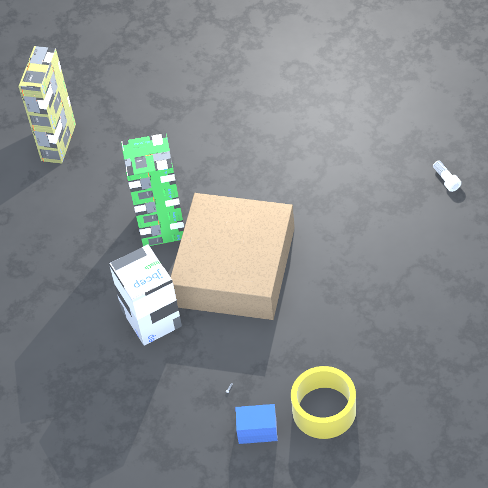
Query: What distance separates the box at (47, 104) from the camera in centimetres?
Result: 229
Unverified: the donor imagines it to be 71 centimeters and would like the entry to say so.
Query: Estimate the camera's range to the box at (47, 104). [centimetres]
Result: 229
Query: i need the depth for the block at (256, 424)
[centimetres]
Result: 206
